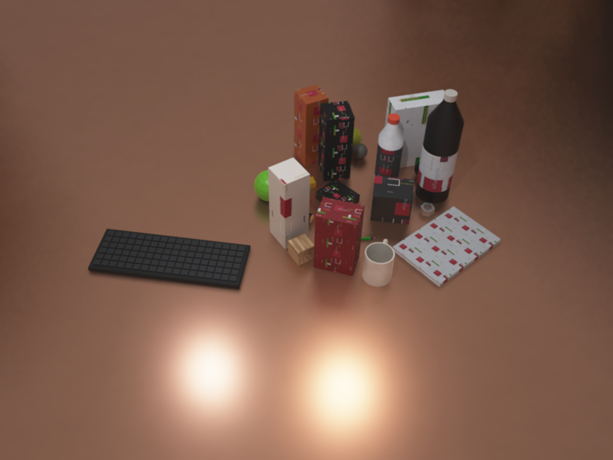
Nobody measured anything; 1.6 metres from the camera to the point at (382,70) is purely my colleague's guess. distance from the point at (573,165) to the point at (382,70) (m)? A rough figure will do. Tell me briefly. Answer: Between the point at (573,165) and the point at (382,70), the distance is 0.7 metres.
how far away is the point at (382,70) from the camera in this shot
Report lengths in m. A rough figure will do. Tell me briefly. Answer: The point at (382,70) sits 2.3 metres from the camera.
